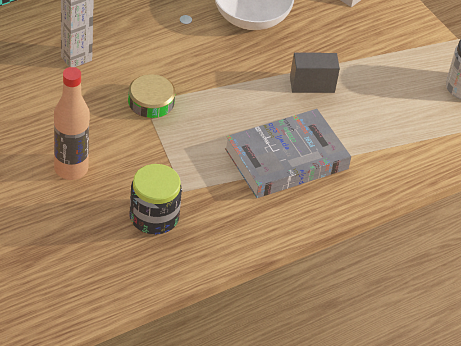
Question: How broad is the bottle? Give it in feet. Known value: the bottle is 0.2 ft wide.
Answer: 0.2 ft

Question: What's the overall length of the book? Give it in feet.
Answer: roughly 0.6 ft

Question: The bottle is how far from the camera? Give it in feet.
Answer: roughly 8.3 ft

